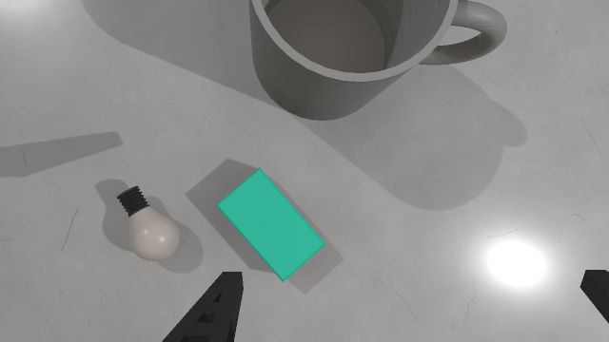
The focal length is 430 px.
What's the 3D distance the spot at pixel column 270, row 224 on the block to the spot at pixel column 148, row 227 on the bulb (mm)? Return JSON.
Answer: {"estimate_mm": 59}
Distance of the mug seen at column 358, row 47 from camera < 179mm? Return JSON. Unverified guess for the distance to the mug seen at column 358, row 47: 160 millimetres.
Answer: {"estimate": false}
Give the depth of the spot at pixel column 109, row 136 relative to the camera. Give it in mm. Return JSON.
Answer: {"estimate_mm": 229}
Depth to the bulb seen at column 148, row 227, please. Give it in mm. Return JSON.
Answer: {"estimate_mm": 207}
